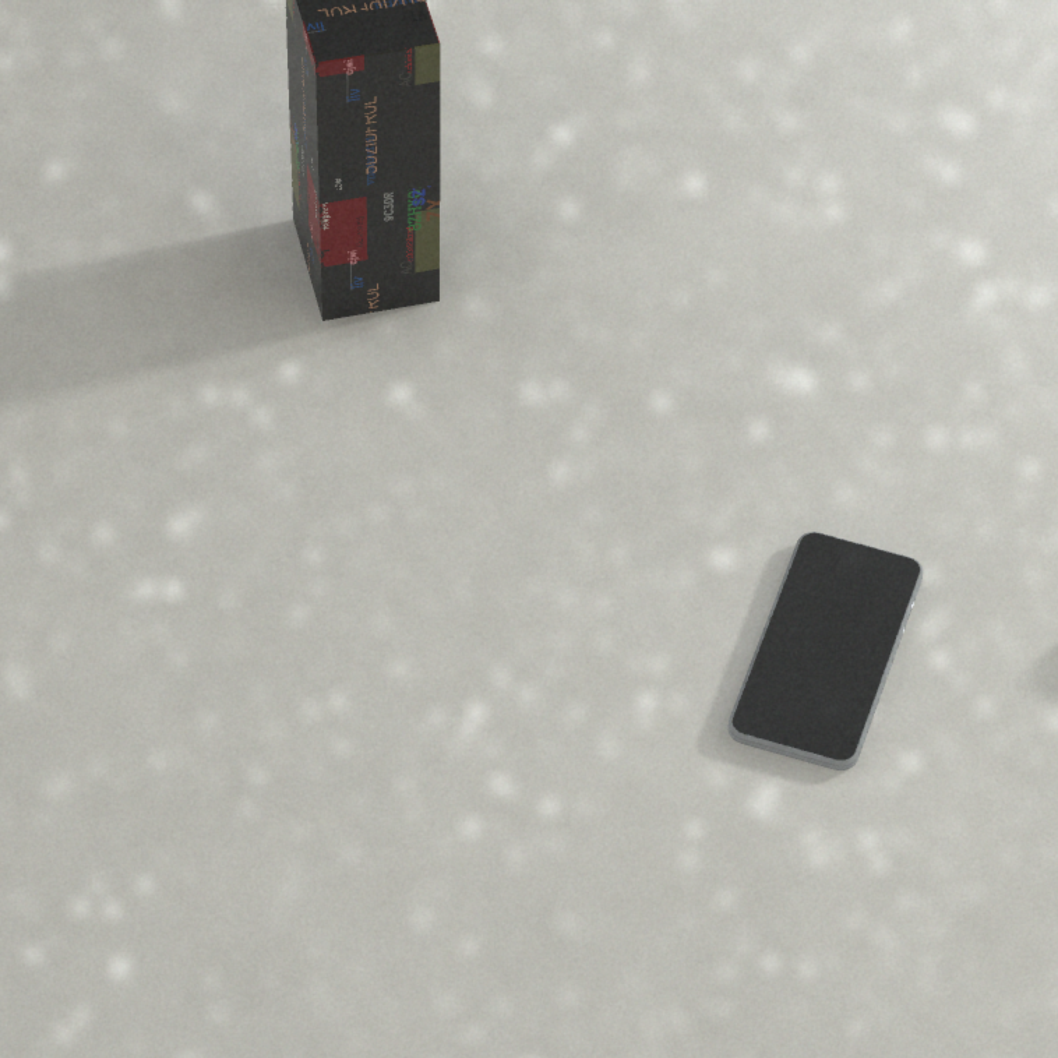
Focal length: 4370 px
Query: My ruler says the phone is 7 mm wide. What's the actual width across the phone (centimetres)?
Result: It looks closer to 7 cm, so I'd double-check that 7 mm.
